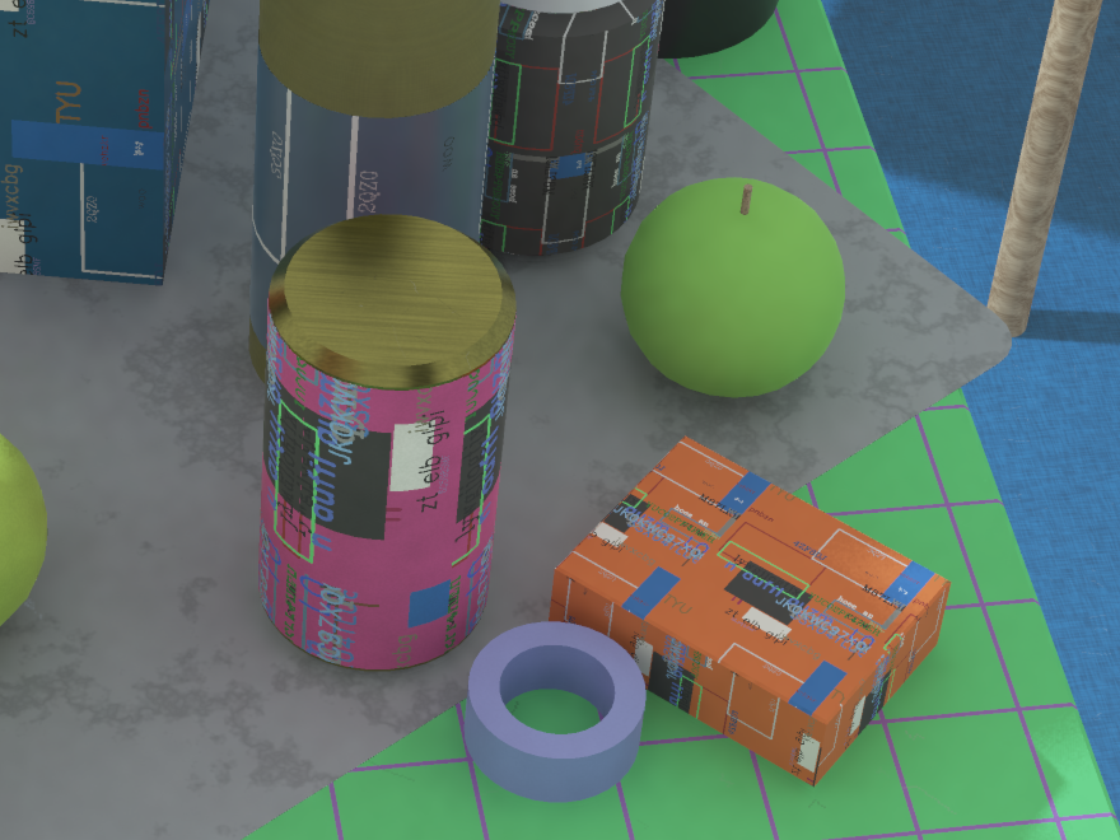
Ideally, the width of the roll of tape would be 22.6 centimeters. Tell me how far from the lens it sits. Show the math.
Physical size ≈ 4.8 cm
Edge pixels: (466, 702), (642, 721)
Apparent size = √((642 - 466)² + (721 - 702)²) = 177 px
Focal length ≈ 3830 px
Depth = focal length · physical size / apparent size = 3830 · 4.8 / 177 = 103.9 cm
